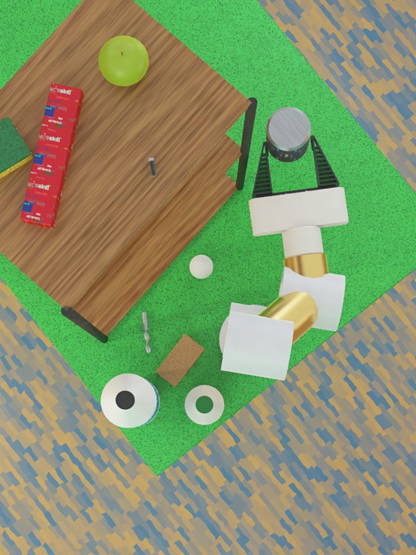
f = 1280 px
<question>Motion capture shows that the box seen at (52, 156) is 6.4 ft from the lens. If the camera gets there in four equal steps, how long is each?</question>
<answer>1.6 ft</answer>
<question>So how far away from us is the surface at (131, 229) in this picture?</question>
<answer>around 6.5 ft</answer>
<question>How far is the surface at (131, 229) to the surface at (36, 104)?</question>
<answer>around 0.8 ft</answer>
